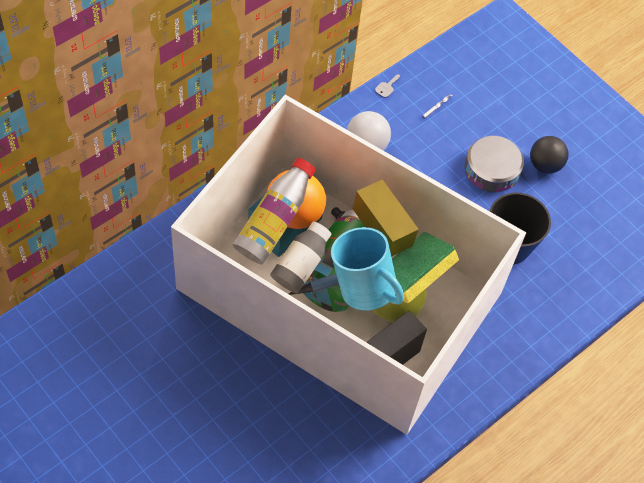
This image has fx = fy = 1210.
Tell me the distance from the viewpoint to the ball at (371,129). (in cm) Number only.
178

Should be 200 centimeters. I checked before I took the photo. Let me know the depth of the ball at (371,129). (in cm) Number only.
200

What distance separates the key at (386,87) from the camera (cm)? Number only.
213

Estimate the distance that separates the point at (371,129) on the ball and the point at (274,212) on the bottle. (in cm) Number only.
32

